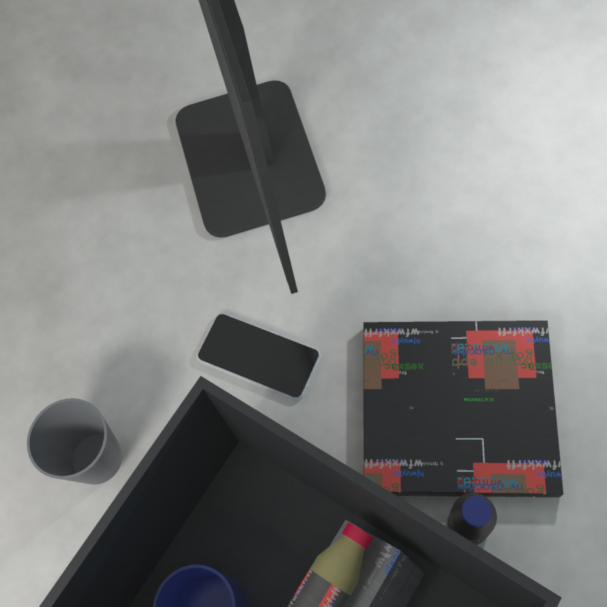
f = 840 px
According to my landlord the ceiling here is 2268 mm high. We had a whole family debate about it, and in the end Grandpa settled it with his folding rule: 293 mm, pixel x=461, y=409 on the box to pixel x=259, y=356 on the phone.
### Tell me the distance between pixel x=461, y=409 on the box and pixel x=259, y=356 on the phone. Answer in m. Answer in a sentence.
Measured point to point, pixel x=461, y=409 on the box and pixel x=259, y=356 on the phone are 0.293 m apart.

